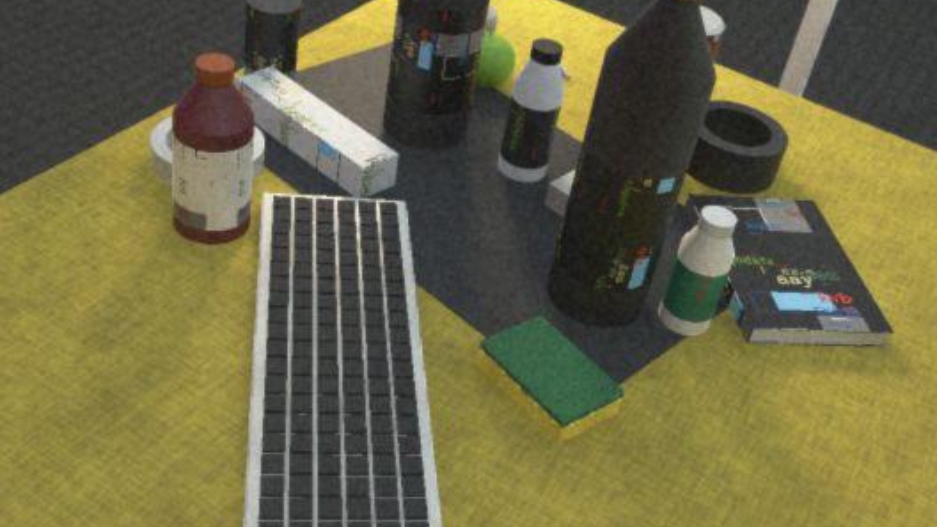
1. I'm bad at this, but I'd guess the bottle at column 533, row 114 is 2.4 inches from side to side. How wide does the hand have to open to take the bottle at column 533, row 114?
Approximately 1.9 inches.
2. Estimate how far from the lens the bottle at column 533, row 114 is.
Approximately 42.7 inches.
